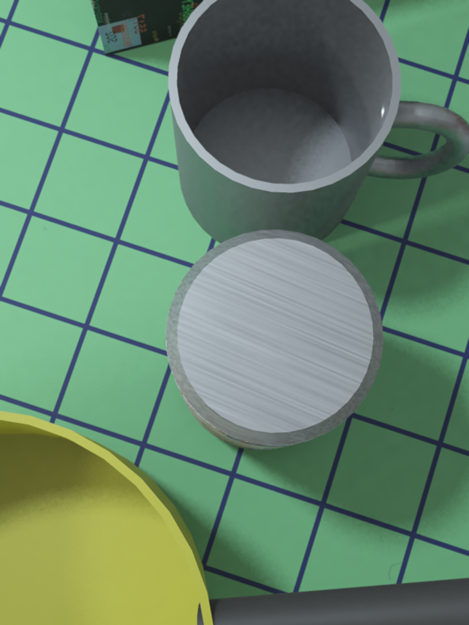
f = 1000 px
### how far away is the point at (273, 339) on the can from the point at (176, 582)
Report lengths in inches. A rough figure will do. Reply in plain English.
In the real scene, the point at (273, 339) on the can and the point at (176, 582) are separated by 6 inches, point to point.

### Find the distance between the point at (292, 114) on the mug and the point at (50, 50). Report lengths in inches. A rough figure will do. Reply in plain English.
The distance from the point at (292, 114) on the mug to the point at (50, 50) is 5 inches.

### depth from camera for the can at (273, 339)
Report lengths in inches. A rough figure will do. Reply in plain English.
The z-distance from the camera to the can at (273, 339) is 13 inches.

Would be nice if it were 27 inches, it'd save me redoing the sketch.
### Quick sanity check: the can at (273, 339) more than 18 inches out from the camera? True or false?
false

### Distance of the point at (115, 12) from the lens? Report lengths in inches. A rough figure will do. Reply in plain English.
Seen from the camera, the point at (115, 12) lies at a depth of 17 inches.

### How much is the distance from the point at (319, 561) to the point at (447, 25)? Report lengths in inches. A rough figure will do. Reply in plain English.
The straight-line distance between the point at (319, 561) and the point at (447, 25) is 10 inches.

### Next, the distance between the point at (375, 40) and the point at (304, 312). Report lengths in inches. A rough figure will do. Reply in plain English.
Between the point at (375, 40) and the point at (304, 312), the distance is 4 inches.

